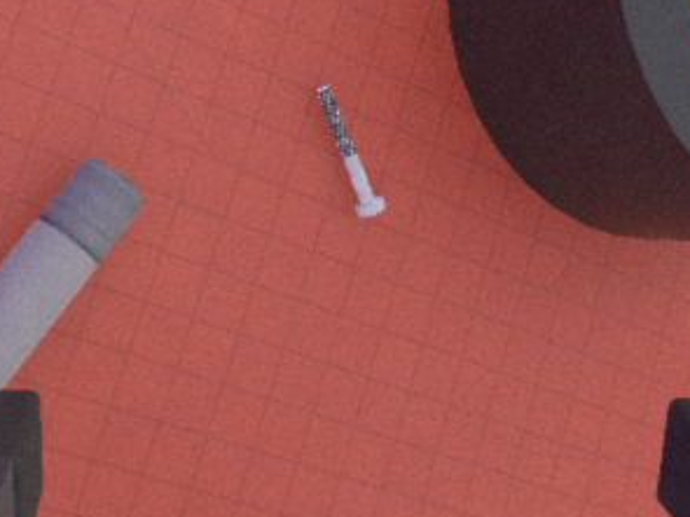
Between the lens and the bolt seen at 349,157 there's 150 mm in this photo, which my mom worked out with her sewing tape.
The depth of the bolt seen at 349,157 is 150 mm.
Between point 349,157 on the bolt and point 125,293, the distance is 38 mm.
